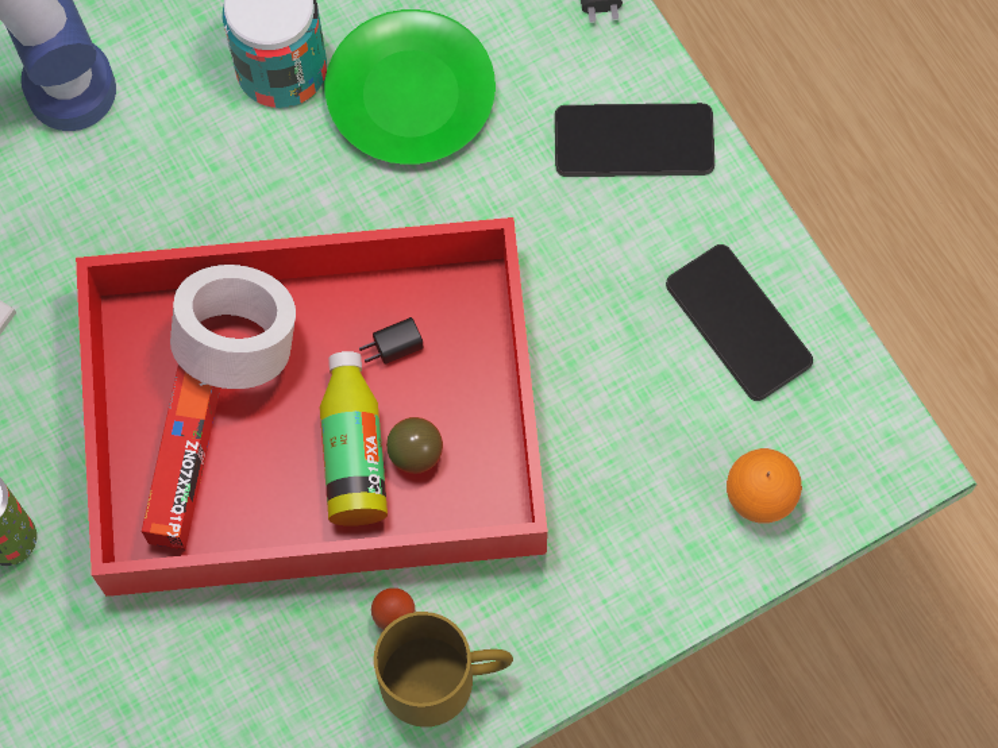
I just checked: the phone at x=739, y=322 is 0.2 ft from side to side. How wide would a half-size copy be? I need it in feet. 0.1
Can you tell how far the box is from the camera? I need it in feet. 5.9
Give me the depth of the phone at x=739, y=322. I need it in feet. 6.1
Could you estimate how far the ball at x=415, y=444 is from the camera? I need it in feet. 5.9
